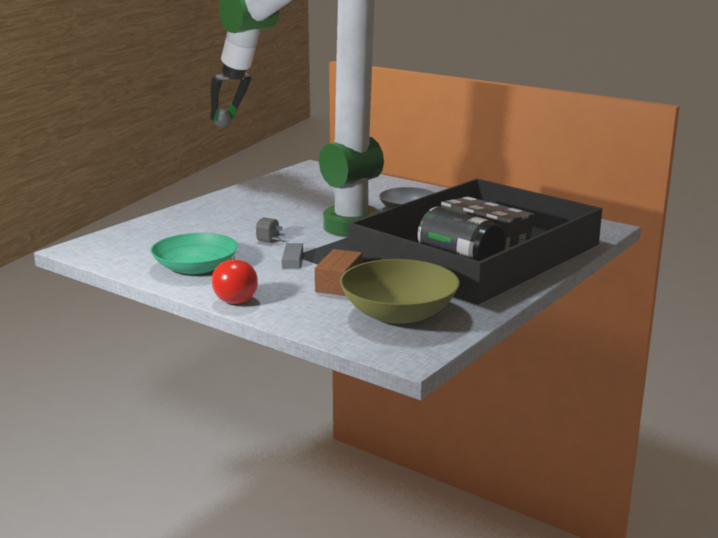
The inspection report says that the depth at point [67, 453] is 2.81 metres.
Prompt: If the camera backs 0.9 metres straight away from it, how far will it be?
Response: 3.71 metres

